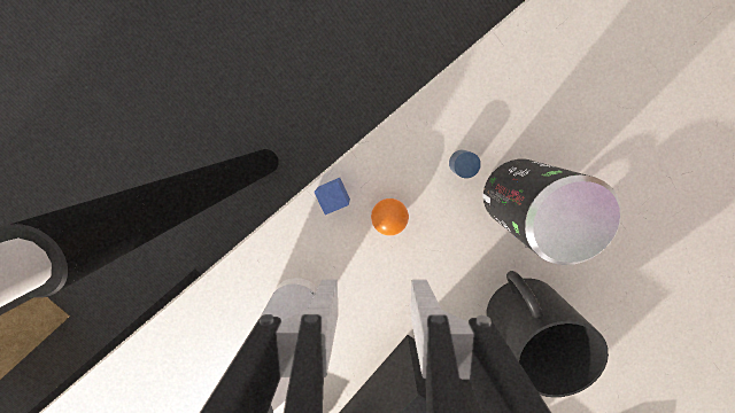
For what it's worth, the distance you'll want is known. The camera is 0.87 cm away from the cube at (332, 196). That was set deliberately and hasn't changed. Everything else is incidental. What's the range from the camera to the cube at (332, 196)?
Roughly 33.6 cm. The 0.87 cm figure must have the wrong number or unit.

